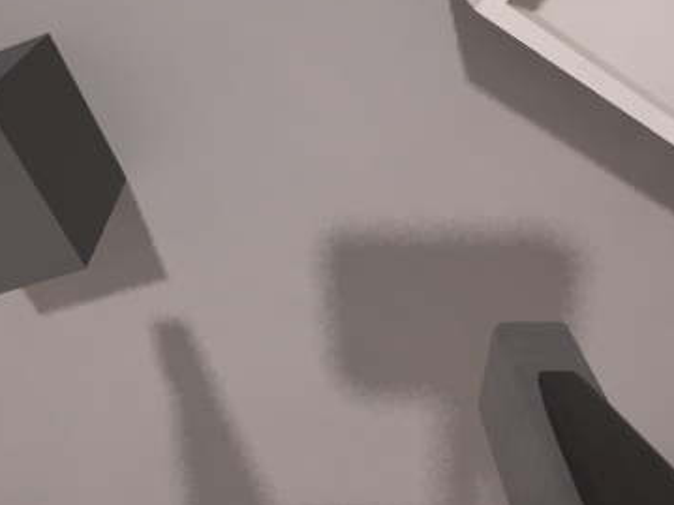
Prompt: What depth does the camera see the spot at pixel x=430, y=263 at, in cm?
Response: 17.9 cm

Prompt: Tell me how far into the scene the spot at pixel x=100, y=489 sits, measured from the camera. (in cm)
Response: 22.4 cm

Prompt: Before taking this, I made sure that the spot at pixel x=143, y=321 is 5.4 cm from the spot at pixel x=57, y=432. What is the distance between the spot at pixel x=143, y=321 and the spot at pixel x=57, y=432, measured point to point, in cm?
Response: 5.4 cm

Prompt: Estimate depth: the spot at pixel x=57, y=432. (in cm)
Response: 20.7 cm

